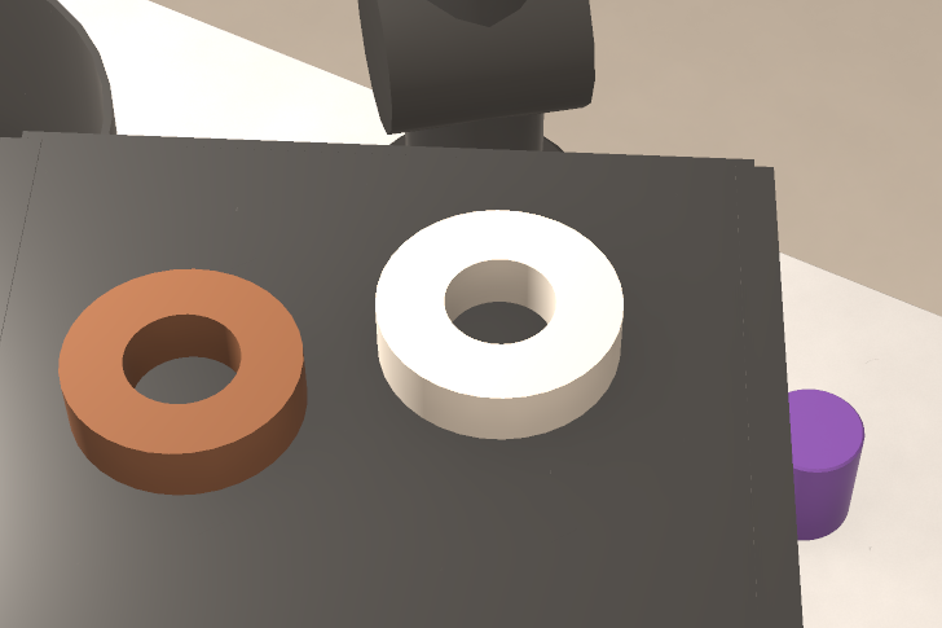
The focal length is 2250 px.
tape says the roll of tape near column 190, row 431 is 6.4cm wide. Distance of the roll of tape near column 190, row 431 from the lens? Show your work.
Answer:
Physical size = 6.4 cm (from the question)
Opposite edges: (65, 404), (303, 359)
Apparent size = √((303 - 65)² + (404 - 359)²) = 242 px
Distance from the camera = focal length · physical size / apparent size = 2250 · 6.4 / 242 = 59.5 cm
